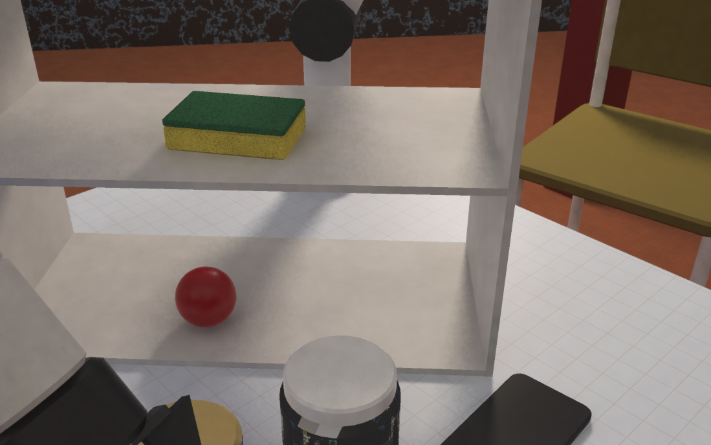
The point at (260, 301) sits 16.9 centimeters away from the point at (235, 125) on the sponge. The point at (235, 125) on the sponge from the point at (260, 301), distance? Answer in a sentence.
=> You said it's 16.9 centimeters.
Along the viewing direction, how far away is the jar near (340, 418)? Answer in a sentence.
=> The camera is 37.1 centimeters from the jar near (340, 418).
